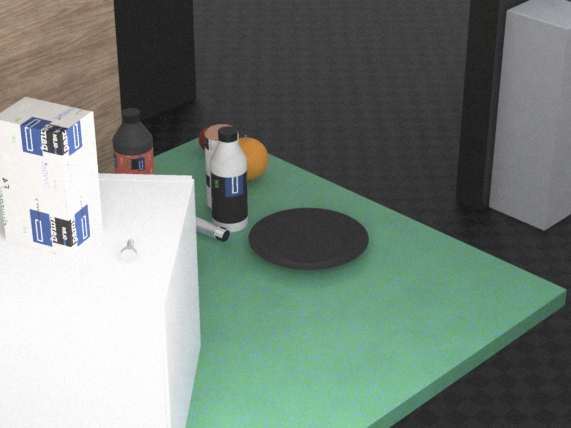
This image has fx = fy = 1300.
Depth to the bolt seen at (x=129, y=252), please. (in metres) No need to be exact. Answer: 1.5 metres
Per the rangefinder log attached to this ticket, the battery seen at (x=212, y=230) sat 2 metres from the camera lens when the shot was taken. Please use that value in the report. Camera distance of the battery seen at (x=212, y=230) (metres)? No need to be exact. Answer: 2 metres
